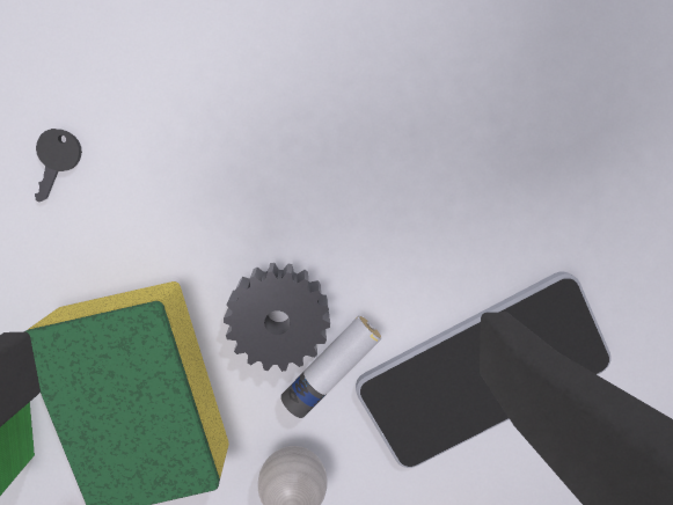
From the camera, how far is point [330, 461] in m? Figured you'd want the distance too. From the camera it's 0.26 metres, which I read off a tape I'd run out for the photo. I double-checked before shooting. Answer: 0.26 metres
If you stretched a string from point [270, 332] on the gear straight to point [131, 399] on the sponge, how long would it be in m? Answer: Approximately 0.063 metres
